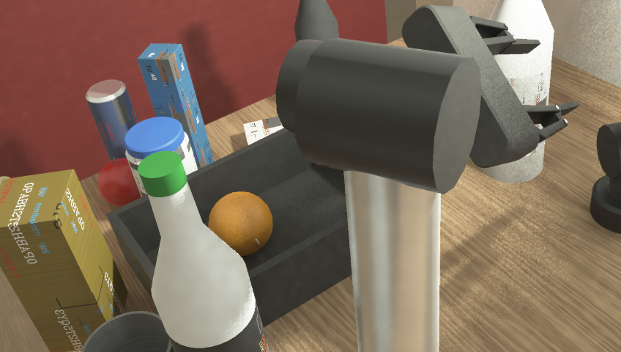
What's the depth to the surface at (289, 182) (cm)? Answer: 92.9 centimetres
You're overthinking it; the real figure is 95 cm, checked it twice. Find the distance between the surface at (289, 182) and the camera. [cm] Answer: 95 centimetres
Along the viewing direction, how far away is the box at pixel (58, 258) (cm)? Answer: 69.1 centimetres
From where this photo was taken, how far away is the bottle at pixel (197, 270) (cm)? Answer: 52.9 centimetres
